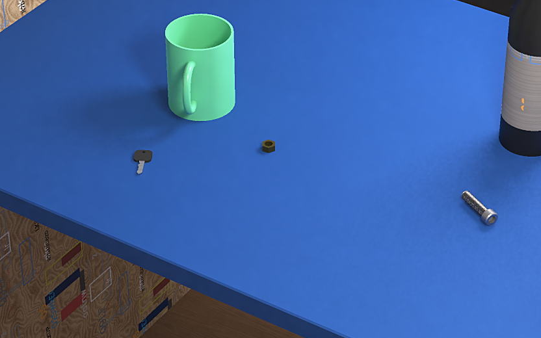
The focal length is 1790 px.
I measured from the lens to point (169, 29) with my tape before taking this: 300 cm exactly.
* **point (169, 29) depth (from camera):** 300 cm
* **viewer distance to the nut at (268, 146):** 295 cm
